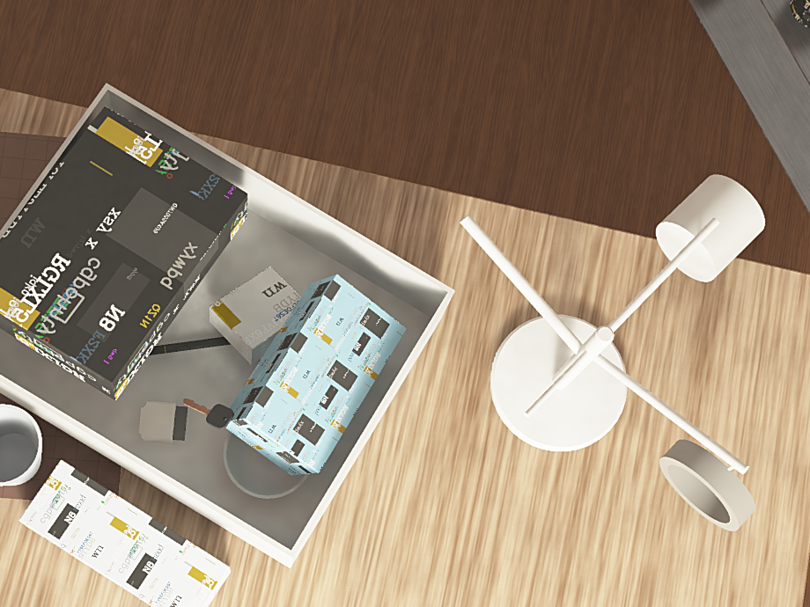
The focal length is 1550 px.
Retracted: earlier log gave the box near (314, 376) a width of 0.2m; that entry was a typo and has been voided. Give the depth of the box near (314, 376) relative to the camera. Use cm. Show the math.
Actual size ≈ 10.7 cm
Endpoints: (269, 345), (359, 404)
Size in the image = √((359 - 269)² + (404 - 345)²) = 108 px
Distance = focal length · actual size / size in the image = 1550 · 10.7 / 108 = 153.6 cm
